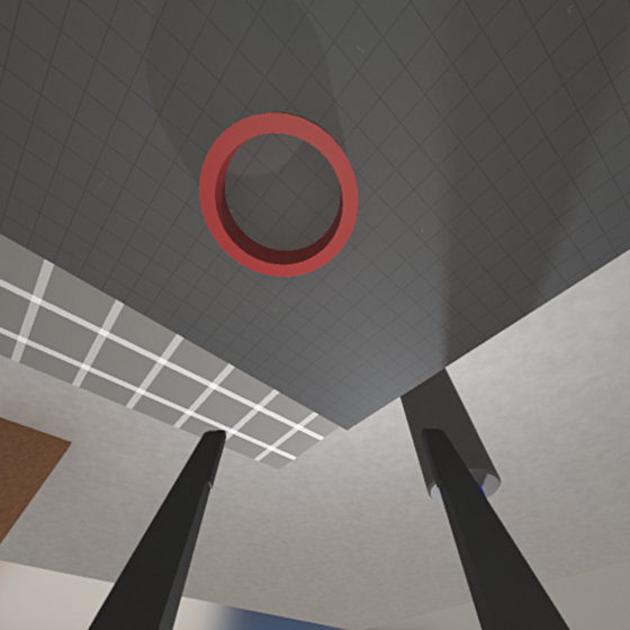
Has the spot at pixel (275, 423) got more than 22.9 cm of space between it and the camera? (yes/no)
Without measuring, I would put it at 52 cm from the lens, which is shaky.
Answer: Yes
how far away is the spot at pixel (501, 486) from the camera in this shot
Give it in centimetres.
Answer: 206.5 cm
